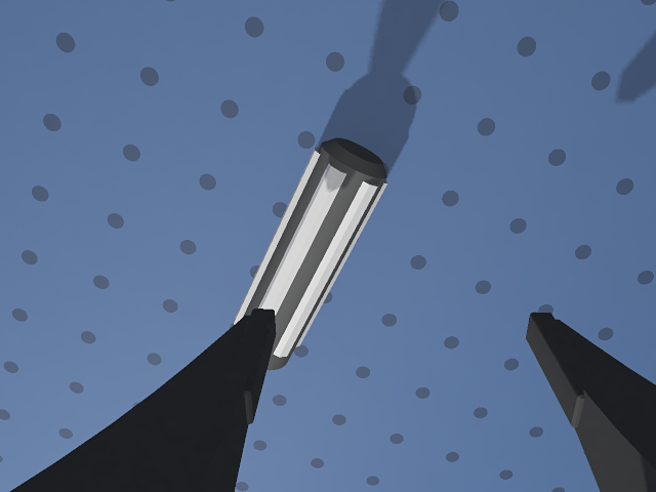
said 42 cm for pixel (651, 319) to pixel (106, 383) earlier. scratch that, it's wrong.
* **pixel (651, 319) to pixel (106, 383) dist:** 20 cm
